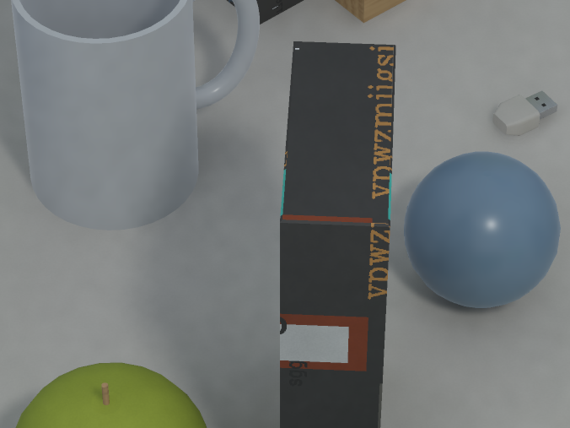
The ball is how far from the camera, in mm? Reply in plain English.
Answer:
The distance from the camera to the ball is 976 mm.
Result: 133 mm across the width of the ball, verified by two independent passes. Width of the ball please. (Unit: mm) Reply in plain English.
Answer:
The width across the ball works out to 133 mm.
